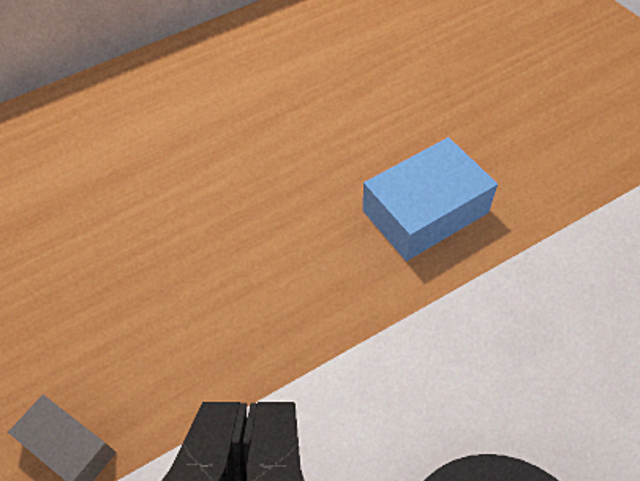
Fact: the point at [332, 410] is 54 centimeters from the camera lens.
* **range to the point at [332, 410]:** 54 centimeters
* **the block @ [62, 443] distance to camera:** 50.4 centimeters
